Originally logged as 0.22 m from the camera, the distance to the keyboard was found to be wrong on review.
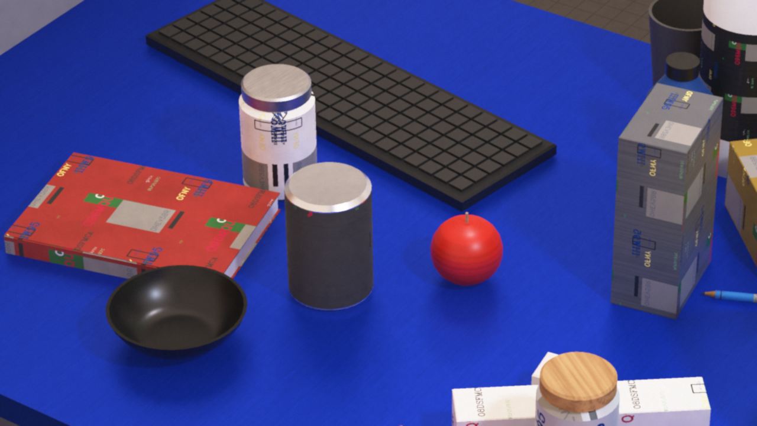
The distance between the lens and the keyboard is 2.39 m.
